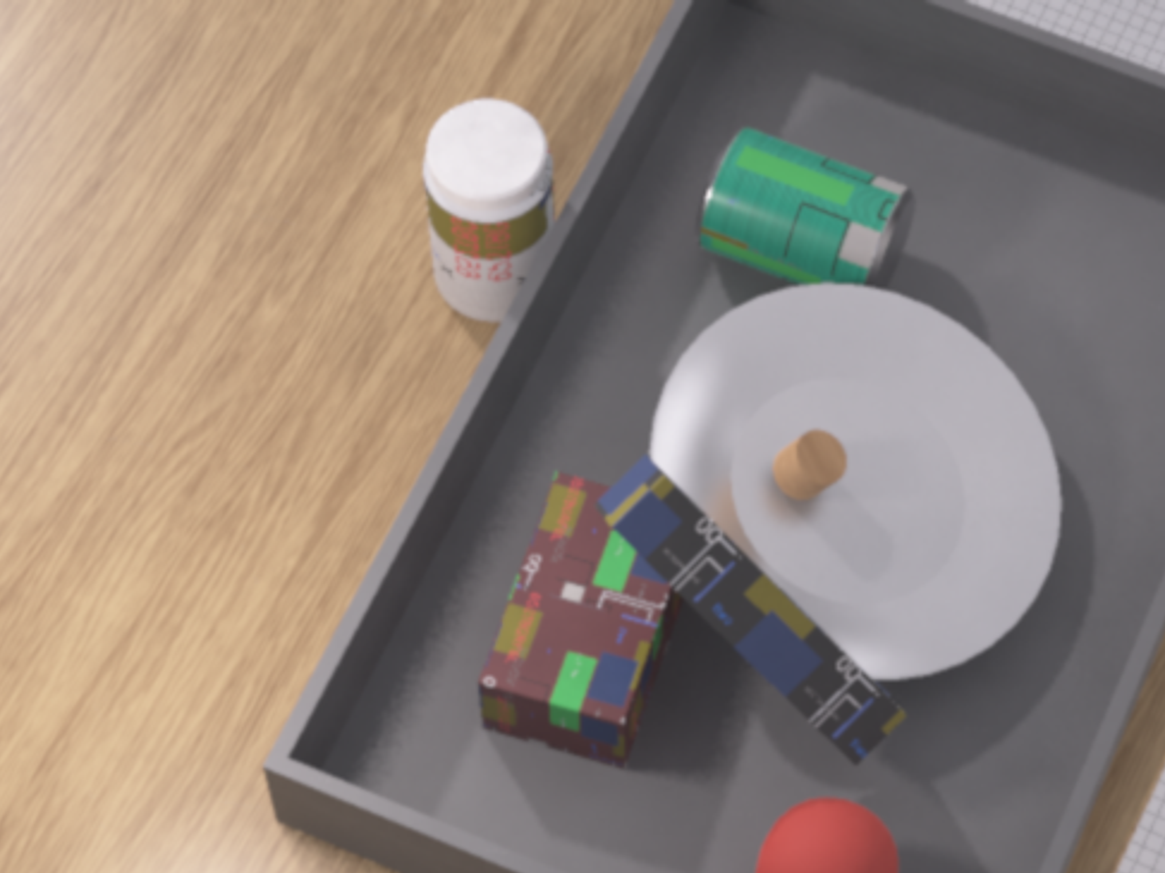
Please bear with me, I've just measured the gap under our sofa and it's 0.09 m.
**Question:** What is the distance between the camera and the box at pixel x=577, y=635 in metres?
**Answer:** Estimated at 1.83 m.

